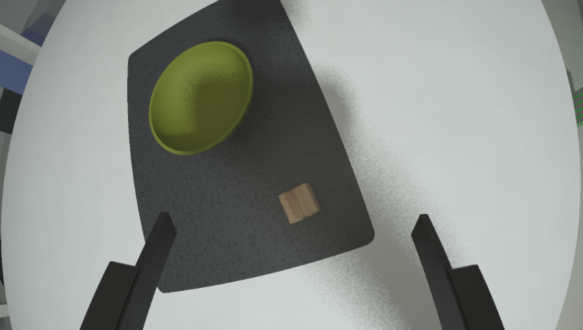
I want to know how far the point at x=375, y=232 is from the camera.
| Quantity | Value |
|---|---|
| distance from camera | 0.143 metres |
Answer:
0.143 metres
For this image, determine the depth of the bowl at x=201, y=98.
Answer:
Around 0.182 metres
